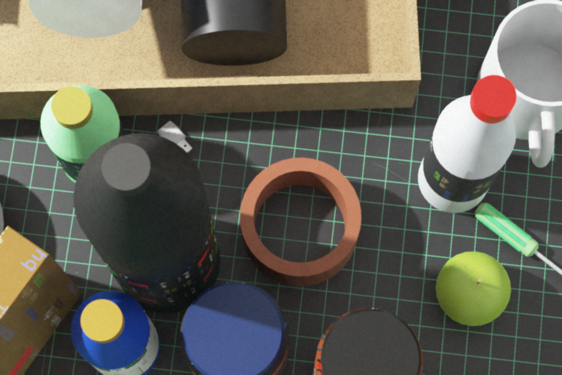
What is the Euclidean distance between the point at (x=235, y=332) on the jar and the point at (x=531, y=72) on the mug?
Around 363 millimeters.
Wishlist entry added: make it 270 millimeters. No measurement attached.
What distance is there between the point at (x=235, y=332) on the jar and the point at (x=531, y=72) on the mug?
About 363 millimeters apart.
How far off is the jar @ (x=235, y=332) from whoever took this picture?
It's 1007 millimeters away.
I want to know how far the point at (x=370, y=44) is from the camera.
1176 millimeters from the camera.
